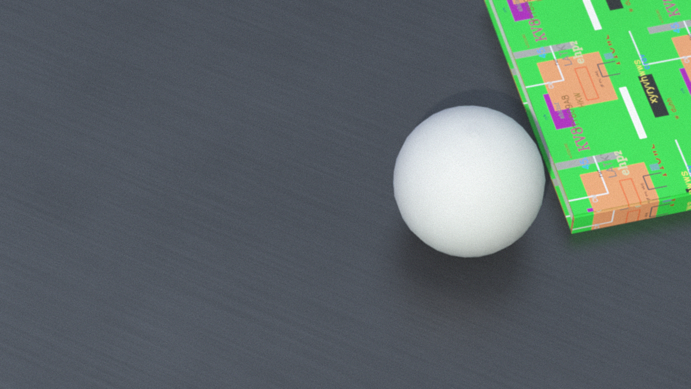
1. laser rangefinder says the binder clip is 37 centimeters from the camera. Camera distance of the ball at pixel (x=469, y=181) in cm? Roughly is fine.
Around 85 centimeters
